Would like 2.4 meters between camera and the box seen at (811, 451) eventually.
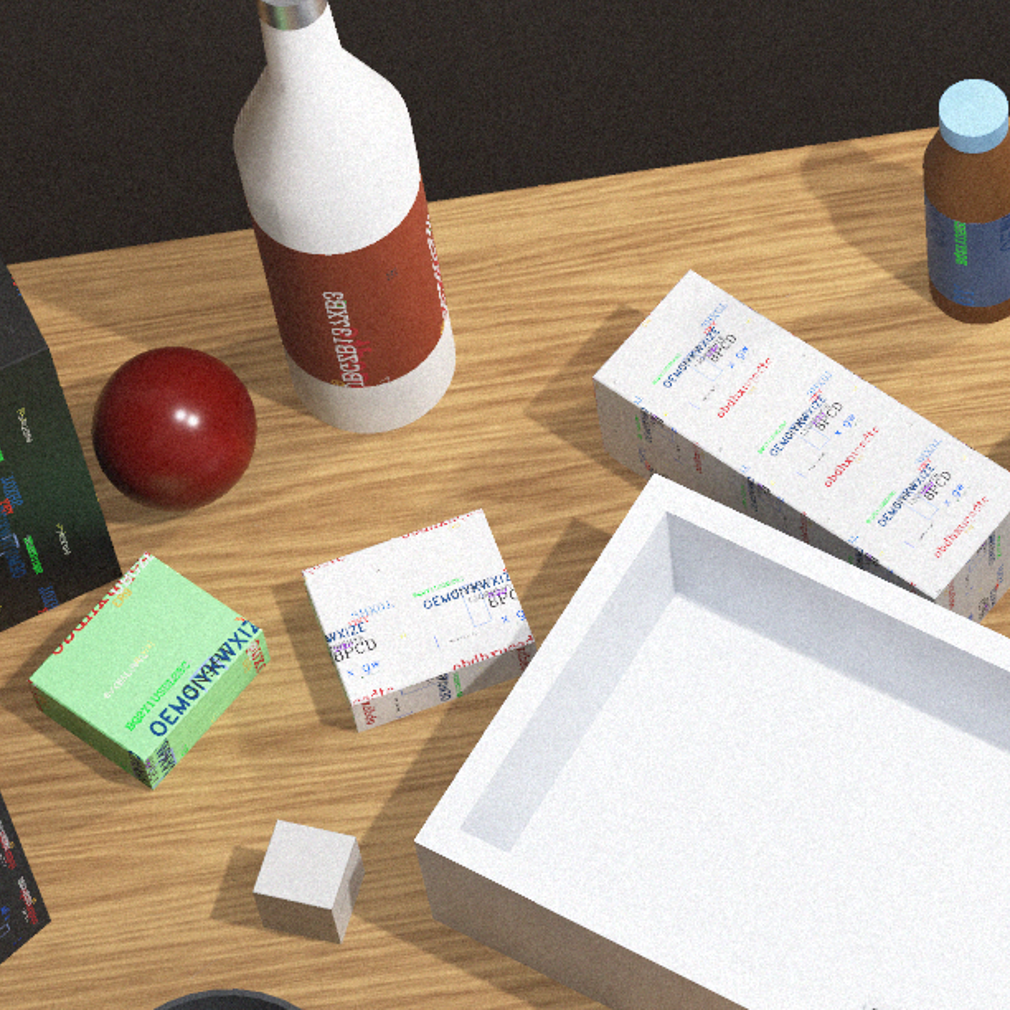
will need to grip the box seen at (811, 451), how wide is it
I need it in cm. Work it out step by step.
Distance from the camera ~ 229.5 cm
Edge pixels: (774, 529), (867, 381)
Apparent size = sqrt((867 - 774)**2 + (529 - 381)**2) = 175 px
Focal length ~ 5270 px
Actual size = distance from the camera * apparent size / focal length = 229.5 * 175 / 5270 = 7.6 cm
